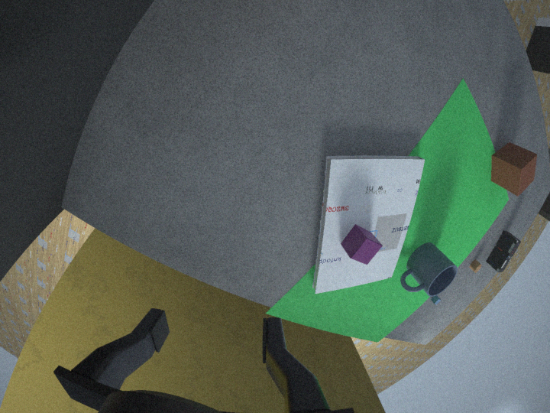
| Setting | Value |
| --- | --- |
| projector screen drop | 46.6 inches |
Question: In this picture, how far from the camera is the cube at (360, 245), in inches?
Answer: Estimated at 12.4 inches.

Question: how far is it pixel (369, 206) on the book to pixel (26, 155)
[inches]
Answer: Estimated: 16 inches.

